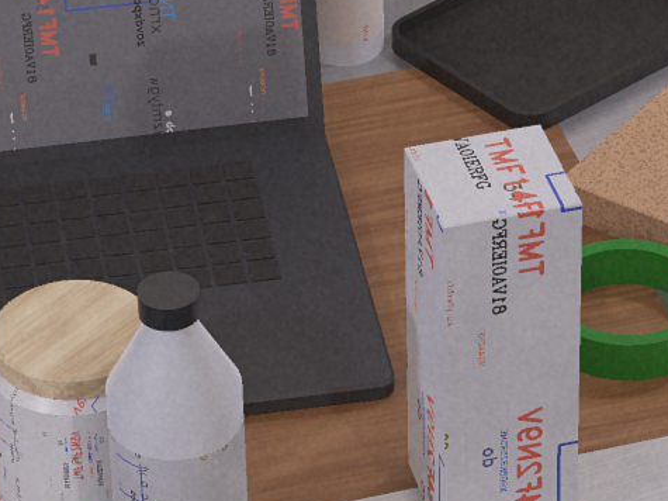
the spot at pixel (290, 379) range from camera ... 2.22 m
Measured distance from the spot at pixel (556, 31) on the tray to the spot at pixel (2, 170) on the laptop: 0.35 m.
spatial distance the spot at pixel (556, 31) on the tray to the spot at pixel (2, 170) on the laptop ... 0.35 m
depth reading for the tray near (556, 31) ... 2.5 m
